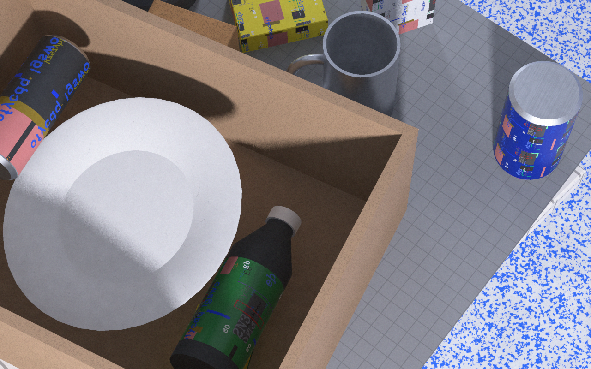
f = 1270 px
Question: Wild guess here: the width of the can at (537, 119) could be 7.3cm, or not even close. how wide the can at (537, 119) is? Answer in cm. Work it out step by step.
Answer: Distance from the camera ≈ 115.3 cm
Opposite edges: (502, 107), (570, 133)
Size in pixels = √((570 − 502)² + (133 − 107)²) = 73 px
True size = distance from the camera × size in pixels ÷ focal length = 115.3 × 73 ÷ 1270 = 6.6 cm
